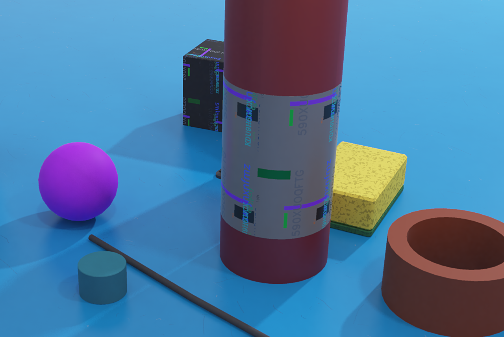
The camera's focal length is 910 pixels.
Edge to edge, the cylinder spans 3 centimeters.
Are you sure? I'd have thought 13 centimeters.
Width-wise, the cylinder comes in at 3 centimeters.
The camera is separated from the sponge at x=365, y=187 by 77 centimeters.
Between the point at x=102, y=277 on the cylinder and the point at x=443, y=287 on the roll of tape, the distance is 24 centimeters.
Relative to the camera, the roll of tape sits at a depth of 63 centimeters.
